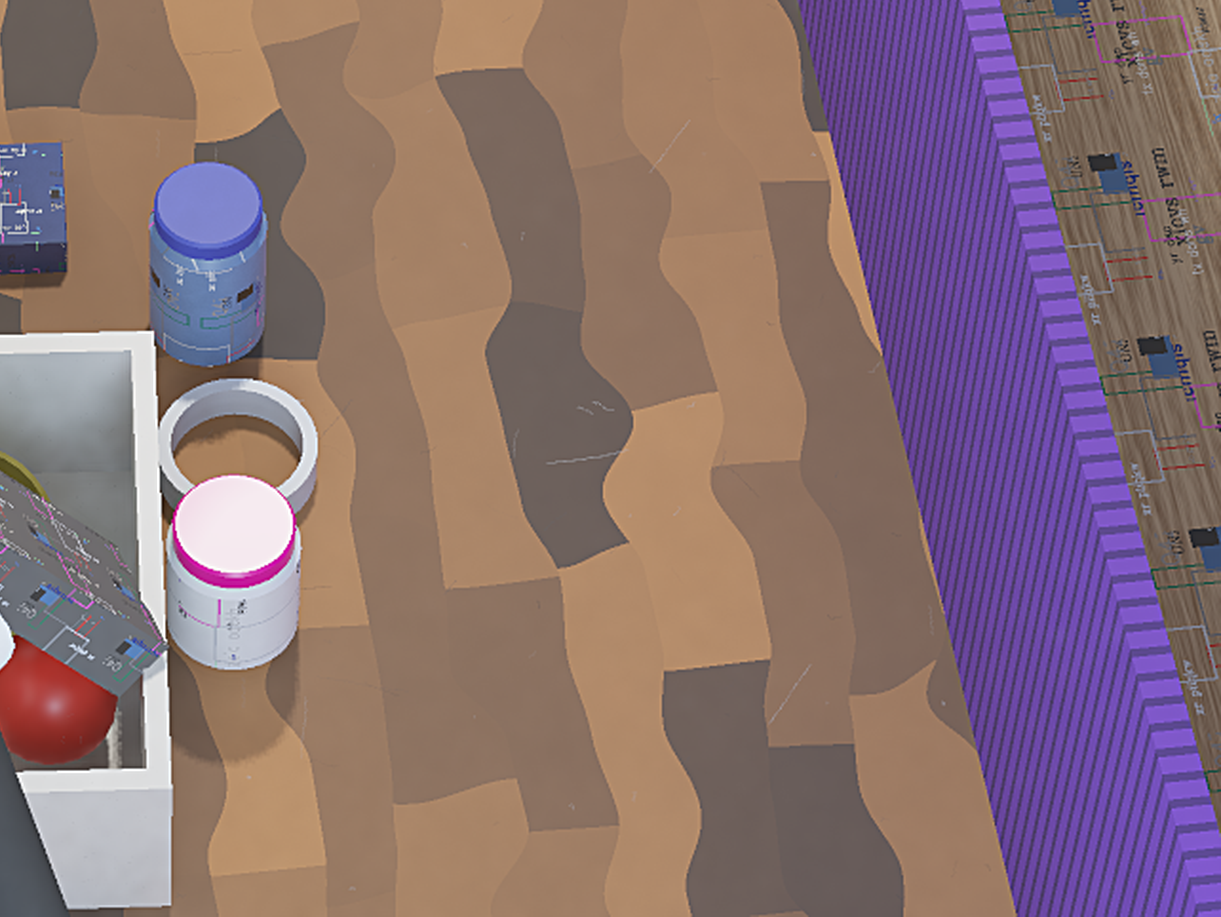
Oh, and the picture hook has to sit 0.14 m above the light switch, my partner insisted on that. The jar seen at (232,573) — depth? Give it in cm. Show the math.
Real size ≈ 7.3 cm
Endpoints: (167, 570), (300, 574)
Apparent size = √((300 − 167)² + (574 − 570)²) = 133 px
Focal length ≈ 6170 px
Depth = focal length × real size ÷ apparent size = 6170 × 7.3 ÷ 133 = 338.7 cm
